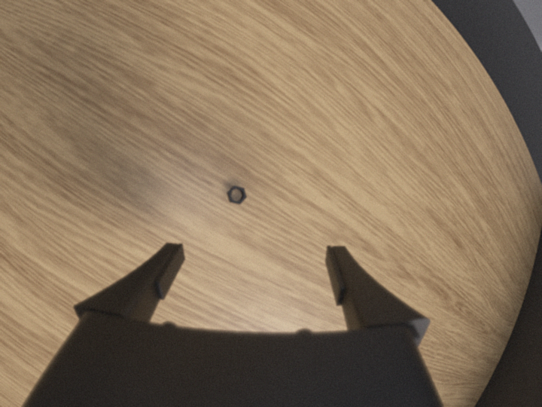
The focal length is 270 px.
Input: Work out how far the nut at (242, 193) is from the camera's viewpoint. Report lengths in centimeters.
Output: 15.3
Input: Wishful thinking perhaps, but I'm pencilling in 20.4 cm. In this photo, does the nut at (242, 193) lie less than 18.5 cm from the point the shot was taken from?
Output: Yes
